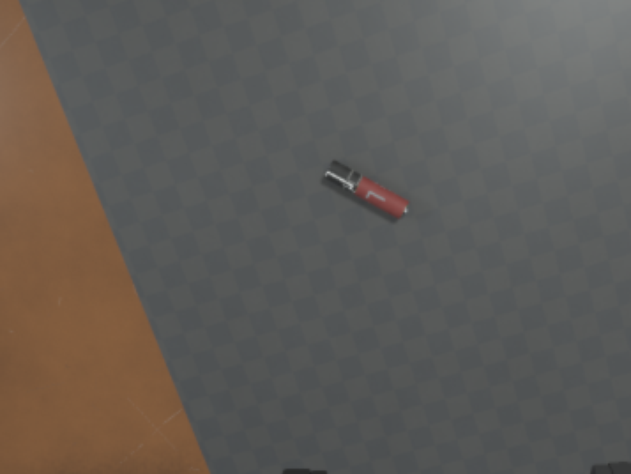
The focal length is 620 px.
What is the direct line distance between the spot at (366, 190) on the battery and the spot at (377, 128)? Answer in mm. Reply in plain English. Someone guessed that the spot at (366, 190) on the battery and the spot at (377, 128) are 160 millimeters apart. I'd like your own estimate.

I get 32 millimeters.

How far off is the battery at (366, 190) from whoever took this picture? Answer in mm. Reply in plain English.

It's about 316 millimeters away.

